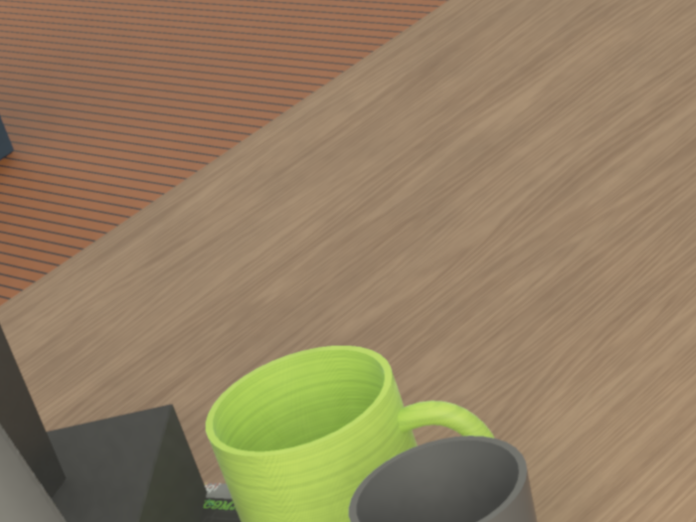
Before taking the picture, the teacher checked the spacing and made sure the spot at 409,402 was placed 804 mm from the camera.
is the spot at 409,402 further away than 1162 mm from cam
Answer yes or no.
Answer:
no
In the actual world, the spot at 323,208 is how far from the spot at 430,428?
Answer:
about 211 mm
